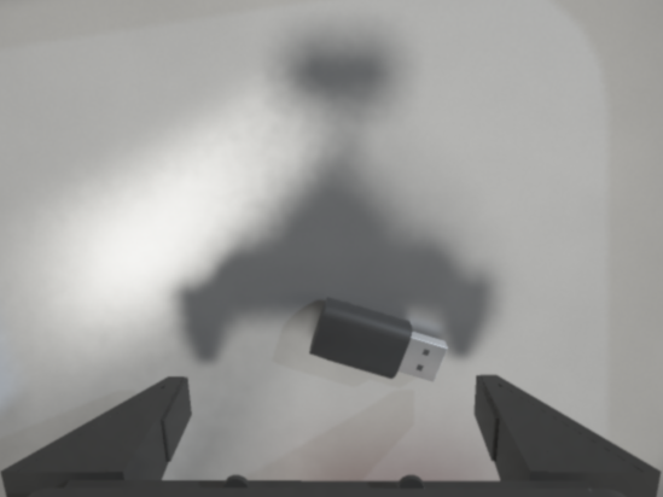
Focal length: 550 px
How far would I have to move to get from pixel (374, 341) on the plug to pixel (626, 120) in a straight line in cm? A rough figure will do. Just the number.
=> 9
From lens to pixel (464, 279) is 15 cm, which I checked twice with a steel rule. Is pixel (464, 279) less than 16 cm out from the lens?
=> Yes.
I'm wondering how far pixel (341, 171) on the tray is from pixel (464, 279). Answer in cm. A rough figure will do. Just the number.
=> 4
